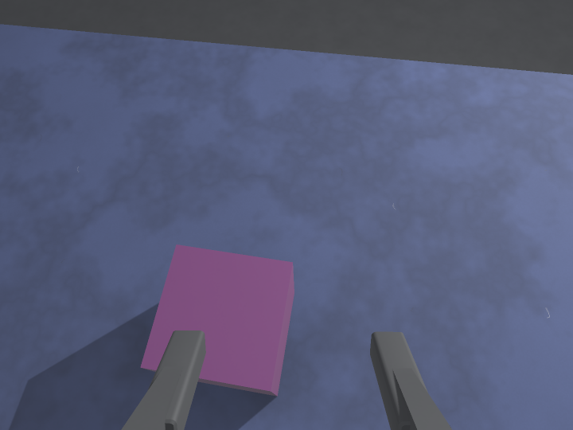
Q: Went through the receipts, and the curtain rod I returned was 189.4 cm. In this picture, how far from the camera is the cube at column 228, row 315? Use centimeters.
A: around 16.3 cm
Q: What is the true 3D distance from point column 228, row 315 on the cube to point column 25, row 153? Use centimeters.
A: around 17.6 cm
